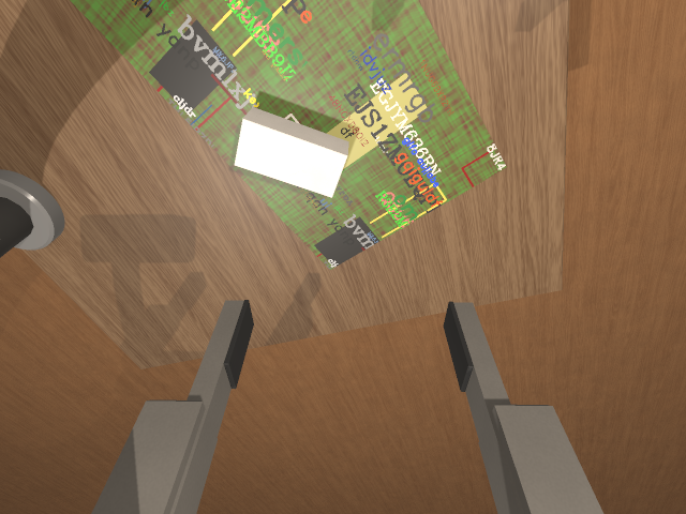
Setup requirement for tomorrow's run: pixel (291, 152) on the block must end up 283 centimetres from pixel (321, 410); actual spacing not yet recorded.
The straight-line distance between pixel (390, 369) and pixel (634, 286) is 92 centimetres.
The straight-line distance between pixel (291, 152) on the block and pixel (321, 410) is 168 centimetres.
